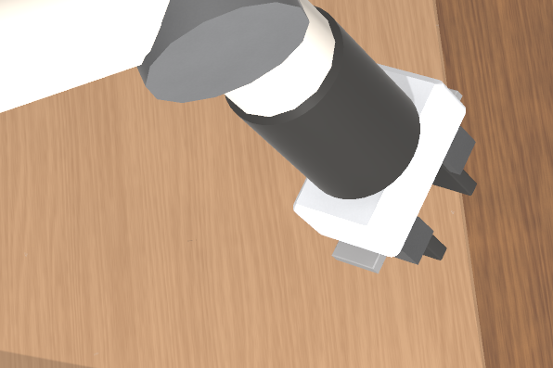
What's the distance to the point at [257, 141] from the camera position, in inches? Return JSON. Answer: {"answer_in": 53.2}
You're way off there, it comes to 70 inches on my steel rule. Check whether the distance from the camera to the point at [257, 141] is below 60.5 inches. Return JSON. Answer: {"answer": false}
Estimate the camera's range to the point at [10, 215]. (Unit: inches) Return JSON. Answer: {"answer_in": 69.3}
